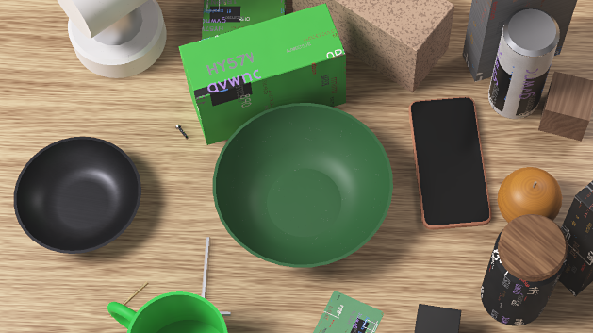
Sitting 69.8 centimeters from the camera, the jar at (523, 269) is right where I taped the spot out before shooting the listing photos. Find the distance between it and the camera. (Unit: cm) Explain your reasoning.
Depth = 69.8 cm (from the question)
No estimate is needed, so the answer is 69.8 cm.
